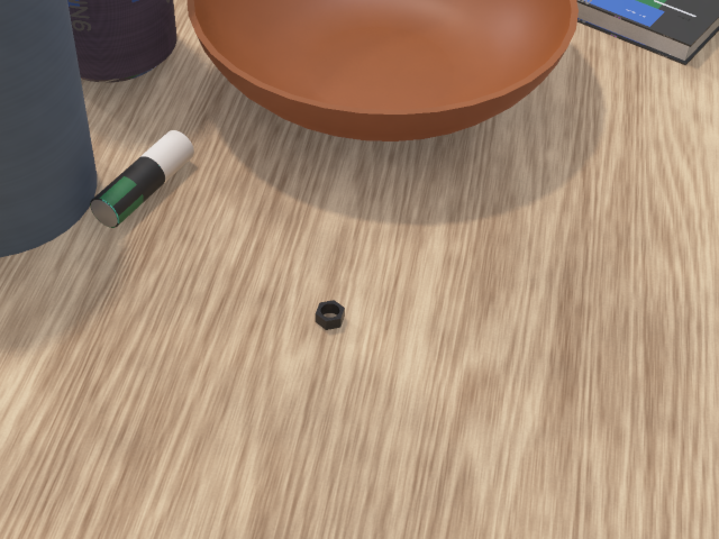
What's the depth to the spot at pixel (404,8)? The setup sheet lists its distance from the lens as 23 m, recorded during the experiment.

Roughly 22.7in. The 23 m figure must have the wrong number or unit.

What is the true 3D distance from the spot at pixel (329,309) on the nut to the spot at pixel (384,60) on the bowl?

6.2in

